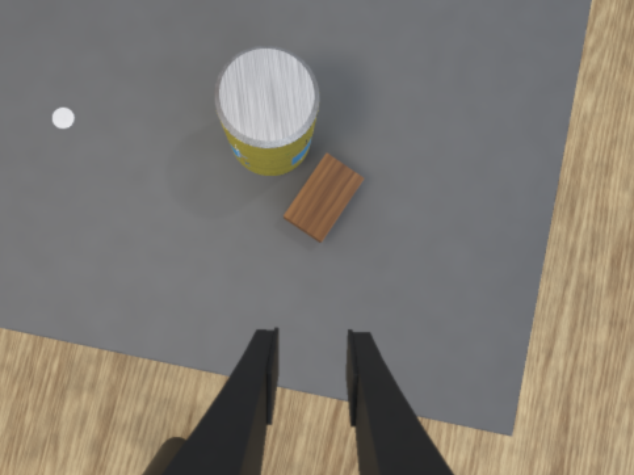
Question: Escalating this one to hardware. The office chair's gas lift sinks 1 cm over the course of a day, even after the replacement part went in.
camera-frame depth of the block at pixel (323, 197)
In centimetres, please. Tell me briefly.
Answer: Close to 42 cm.

